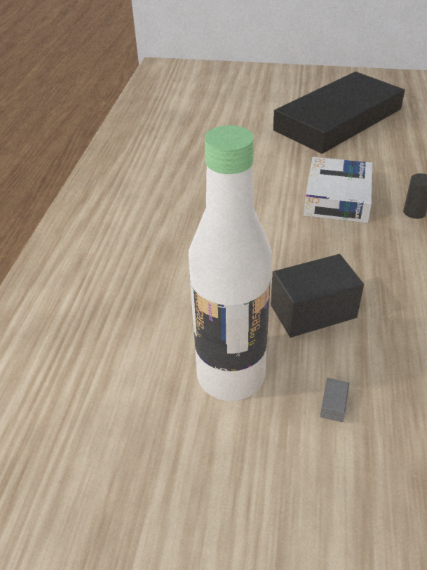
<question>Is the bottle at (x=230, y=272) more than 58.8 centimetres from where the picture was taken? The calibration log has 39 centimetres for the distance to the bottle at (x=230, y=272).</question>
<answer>no</answer>
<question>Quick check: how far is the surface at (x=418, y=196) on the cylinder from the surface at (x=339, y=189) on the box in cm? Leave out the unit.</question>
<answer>8.9</answer>
